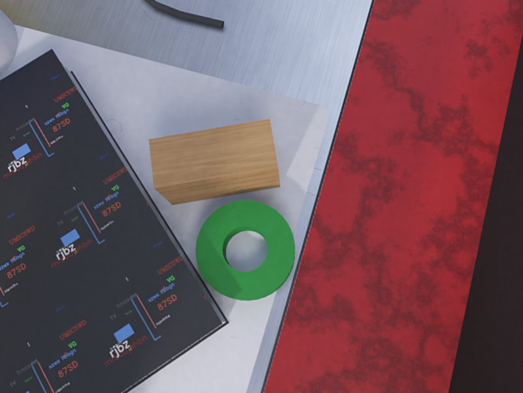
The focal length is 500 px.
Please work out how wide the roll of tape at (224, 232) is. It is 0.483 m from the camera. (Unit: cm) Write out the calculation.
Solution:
Depth = 48.3 cm (given)
Endpoints: (195, 250), (294, 250)
Apparent size = 294 - 195 = 99 px
Actual size = depth * apparent size / focal length = 48.3 * 99 / 500 = 9.6 cm
